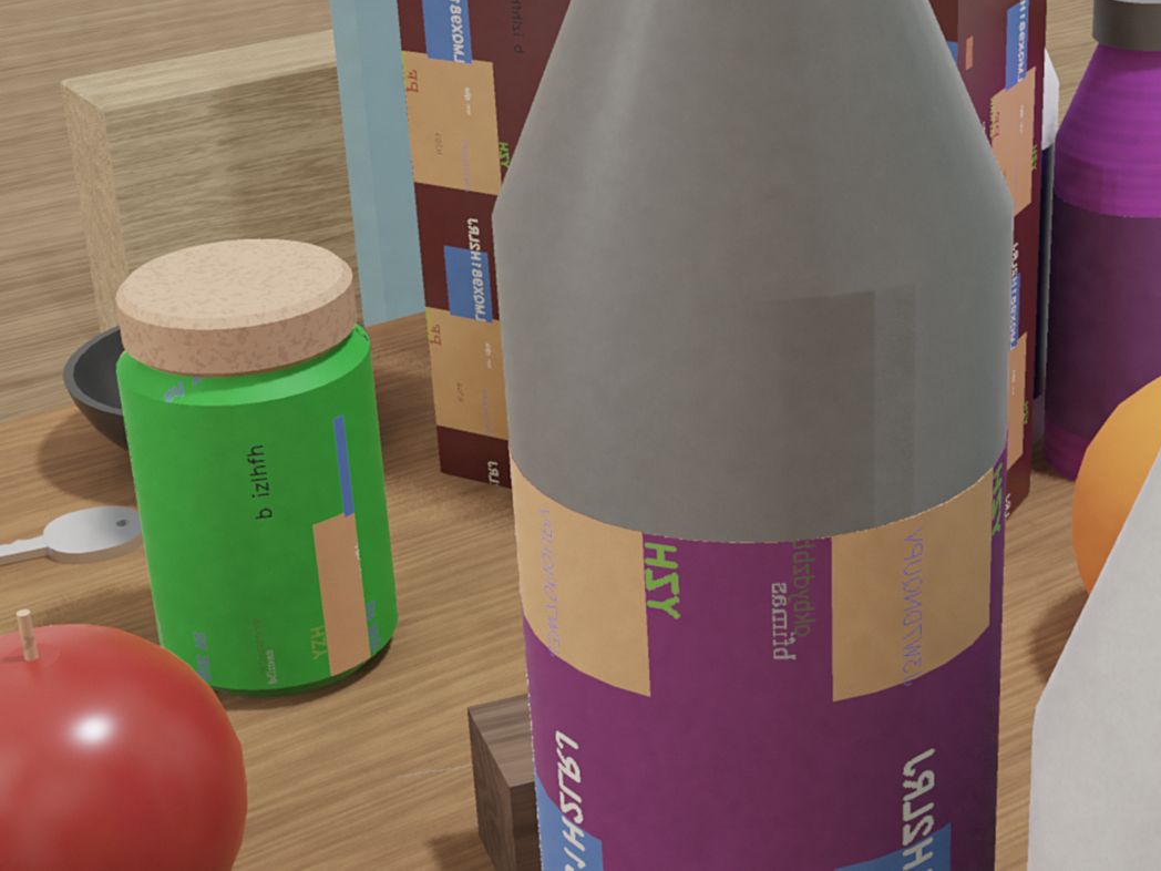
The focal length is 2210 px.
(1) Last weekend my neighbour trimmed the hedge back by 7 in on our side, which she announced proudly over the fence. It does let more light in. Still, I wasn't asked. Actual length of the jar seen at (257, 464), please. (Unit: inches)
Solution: around 4.4 in
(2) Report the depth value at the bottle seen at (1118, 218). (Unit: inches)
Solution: Maybe 24 in.
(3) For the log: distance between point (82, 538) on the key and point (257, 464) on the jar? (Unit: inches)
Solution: Somewhere around 5.1 in.
